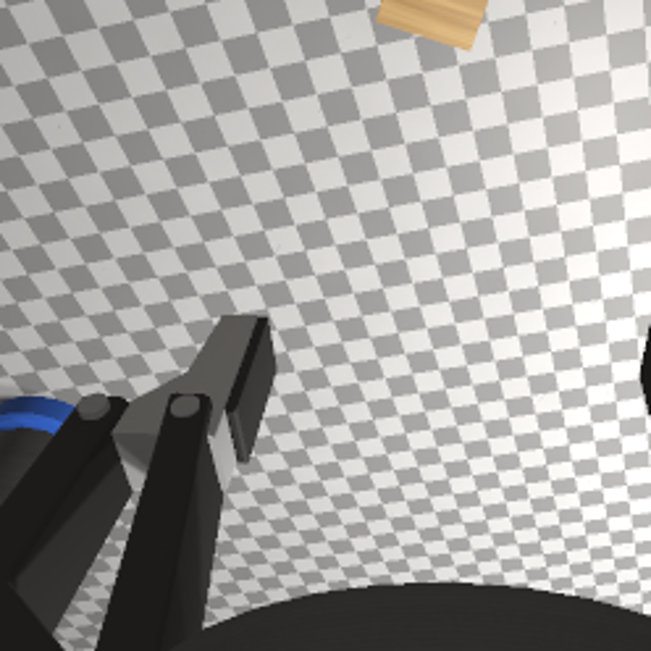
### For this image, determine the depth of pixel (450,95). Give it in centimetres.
39.8 centimetres

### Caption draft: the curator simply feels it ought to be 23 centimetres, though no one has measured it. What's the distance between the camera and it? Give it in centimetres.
39.8 centimetres

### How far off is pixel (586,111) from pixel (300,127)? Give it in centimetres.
16.9 centimetres

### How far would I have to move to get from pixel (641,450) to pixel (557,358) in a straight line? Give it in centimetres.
12.8 centimetres

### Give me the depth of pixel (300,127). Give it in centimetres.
42.6 centimetres

